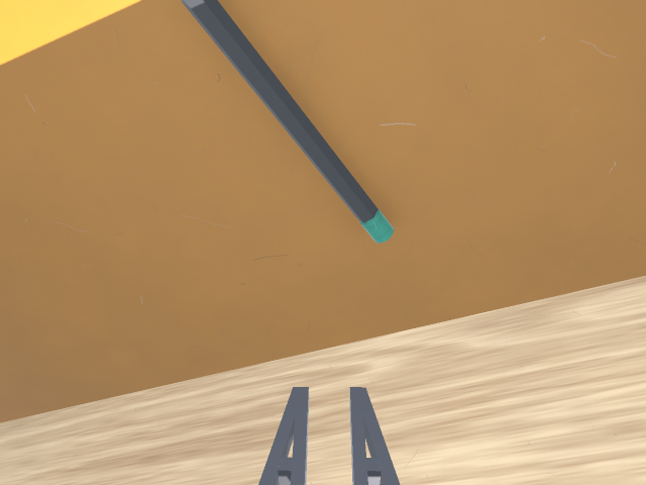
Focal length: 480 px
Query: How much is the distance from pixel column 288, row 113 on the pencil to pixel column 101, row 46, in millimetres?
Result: 75
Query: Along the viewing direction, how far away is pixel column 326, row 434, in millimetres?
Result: 306
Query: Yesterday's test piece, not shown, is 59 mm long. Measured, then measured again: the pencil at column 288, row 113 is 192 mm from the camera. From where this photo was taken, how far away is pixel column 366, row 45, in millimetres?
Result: 185
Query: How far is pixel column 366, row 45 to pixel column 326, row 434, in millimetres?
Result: 238
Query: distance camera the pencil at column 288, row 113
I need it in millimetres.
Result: 192
